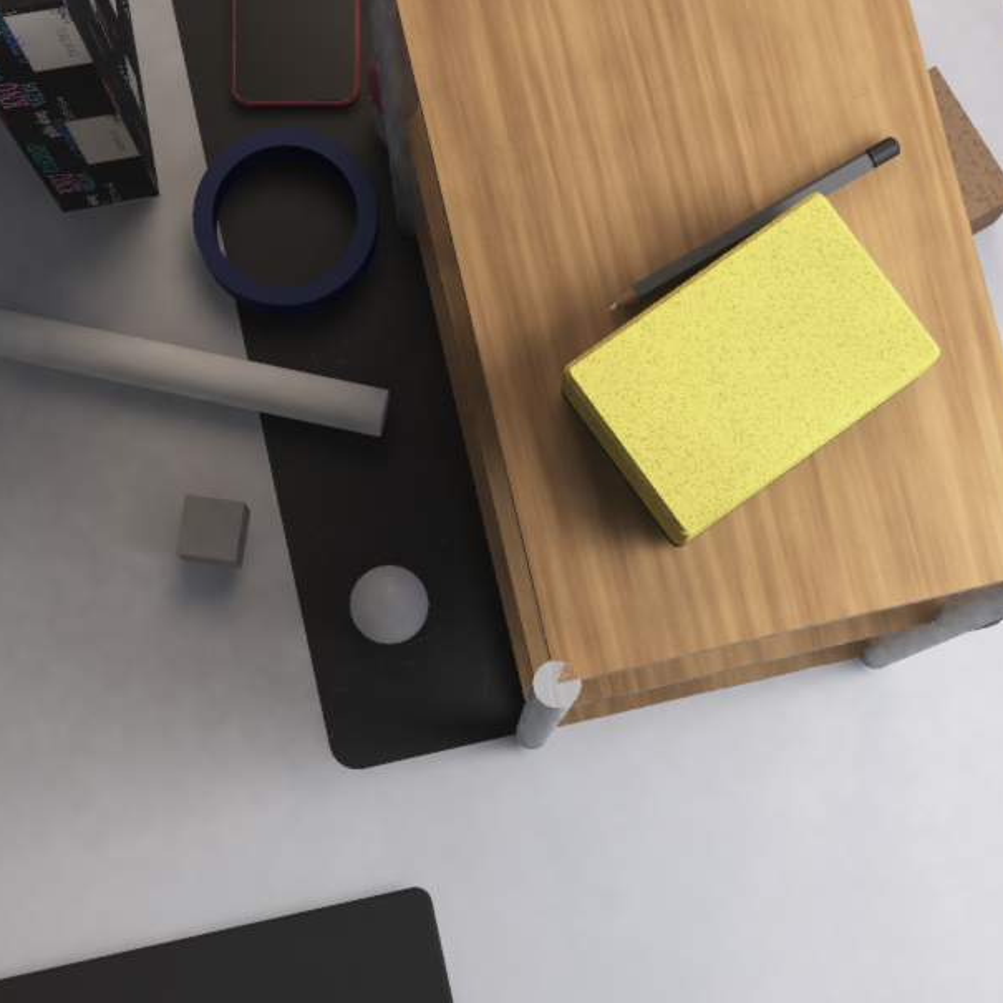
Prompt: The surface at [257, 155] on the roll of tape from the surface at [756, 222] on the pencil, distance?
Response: Looks like 450 mm.

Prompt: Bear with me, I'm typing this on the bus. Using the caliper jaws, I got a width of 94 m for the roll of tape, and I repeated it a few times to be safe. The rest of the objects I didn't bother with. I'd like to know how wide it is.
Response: About 94 mm, going by the photo. Is 94 m a typo?

